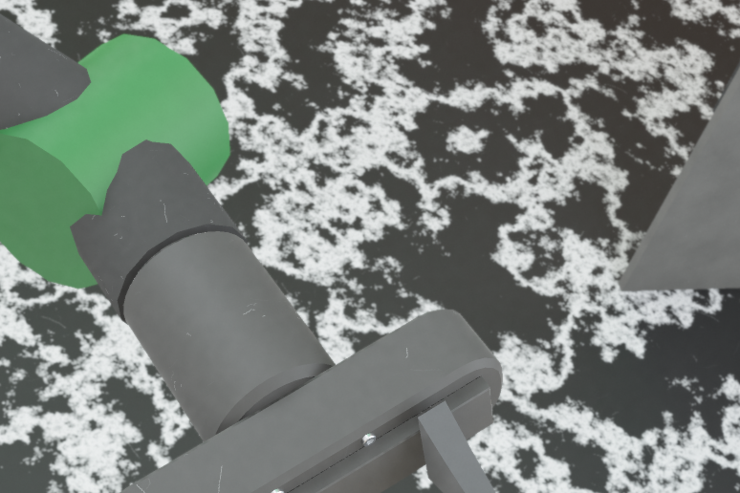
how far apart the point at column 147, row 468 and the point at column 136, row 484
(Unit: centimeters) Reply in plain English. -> About 119.2 cm apart.
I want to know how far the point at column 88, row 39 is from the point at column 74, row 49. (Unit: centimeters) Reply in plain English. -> It comes to 2.8 cm.
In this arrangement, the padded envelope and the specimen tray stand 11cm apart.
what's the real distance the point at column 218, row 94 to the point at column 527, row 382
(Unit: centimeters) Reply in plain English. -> Close to 57.3 cm.
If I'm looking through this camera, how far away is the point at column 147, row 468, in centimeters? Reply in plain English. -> The point at column 147, row 468 sits about 164.8 cm away.
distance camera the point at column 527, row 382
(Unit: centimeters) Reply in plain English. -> Around 184.7 cm.
